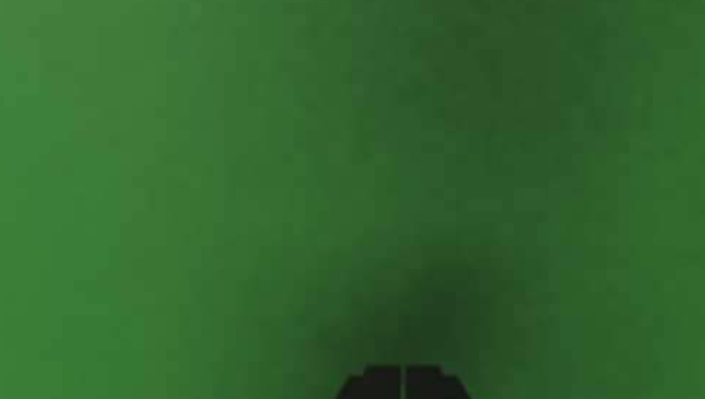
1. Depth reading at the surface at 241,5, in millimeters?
150 mm
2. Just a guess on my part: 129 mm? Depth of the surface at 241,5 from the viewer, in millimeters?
150 mm
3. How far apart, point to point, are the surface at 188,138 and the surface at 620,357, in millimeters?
128 mm
